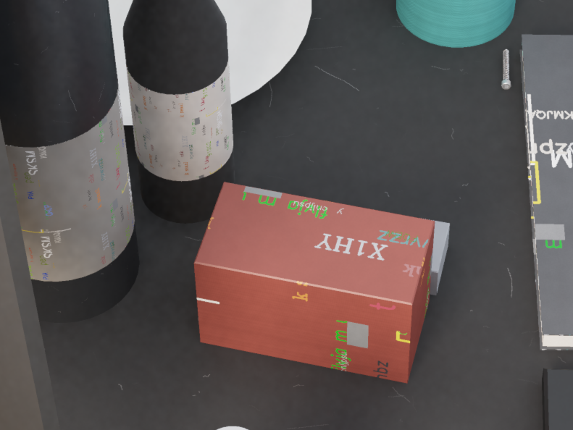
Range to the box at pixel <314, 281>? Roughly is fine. about 104 cm
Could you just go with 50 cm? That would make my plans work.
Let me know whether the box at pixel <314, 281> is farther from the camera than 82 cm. yes
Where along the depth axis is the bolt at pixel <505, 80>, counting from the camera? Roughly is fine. about 124 cm
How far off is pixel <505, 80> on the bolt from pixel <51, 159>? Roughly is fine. about 36 cm
